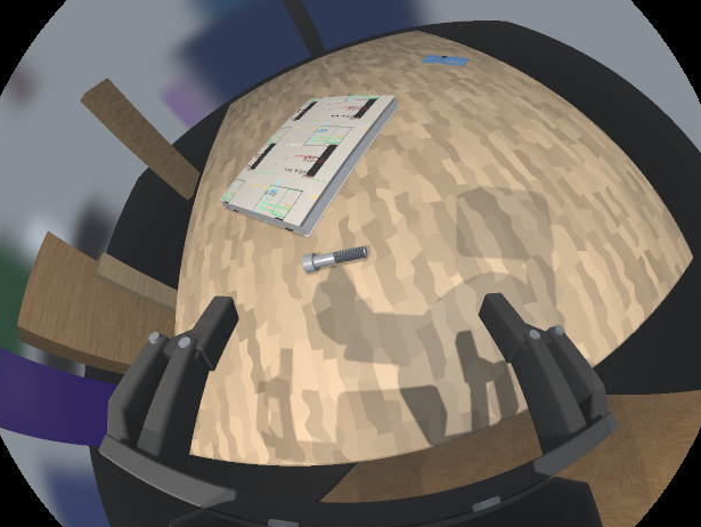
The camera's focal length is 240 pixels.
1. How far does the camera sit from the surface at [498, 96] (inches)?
The distance between the lens and the surface at [498, 96] is 9.4 inches.
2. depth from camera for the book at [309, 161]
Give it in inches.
In camera coordinates, the book at [309, 161] has a depth of 9.6 inches.
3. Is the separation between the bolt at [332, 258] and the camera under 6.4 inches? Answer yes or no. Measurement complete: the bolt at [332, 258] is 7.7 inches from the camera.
No.
